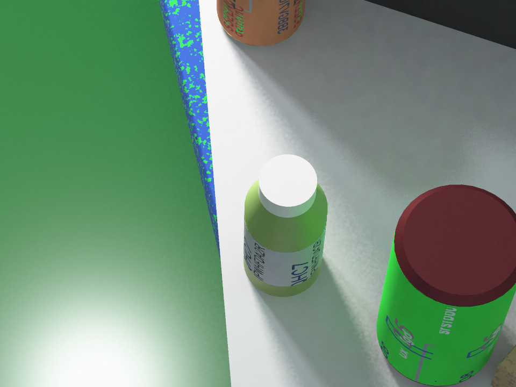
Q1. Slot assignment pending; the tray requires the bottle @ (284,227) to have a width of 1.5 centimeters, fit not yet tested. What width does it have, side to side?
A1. 4.3 centimeters

